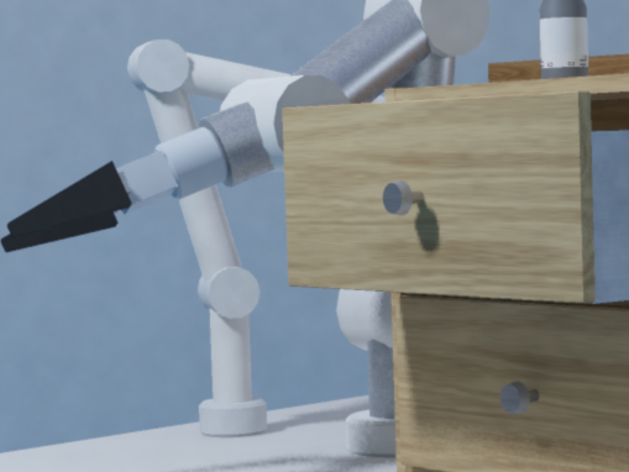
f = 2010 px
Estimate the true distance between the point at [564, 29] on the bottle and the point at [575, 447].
0.4 m
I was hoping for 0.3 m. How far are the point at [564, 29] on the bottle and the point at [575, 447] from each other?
0.4 m
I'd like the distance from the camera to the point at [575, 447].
1.62 m
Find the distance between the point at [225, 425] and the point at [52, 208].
0.47 m
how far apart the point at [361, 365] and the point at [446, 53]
2.36 m
